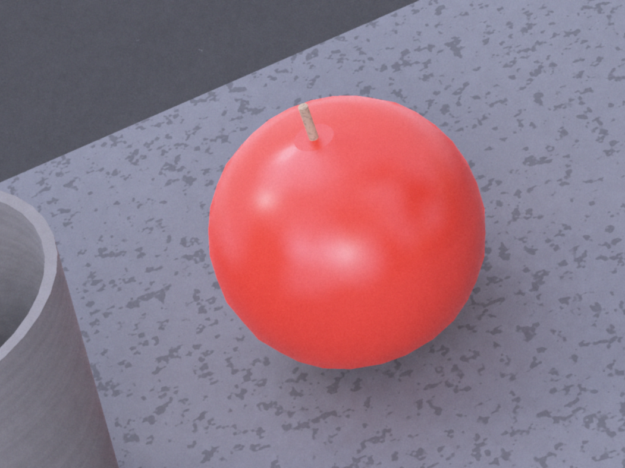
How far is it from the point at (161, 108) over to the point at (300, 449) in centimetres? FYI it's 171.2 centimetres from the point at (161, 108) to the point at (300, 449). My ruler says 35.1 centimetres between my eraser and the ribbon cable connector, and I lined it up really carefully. 171.2
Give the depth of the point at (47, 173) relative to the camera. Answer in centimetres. 69.5
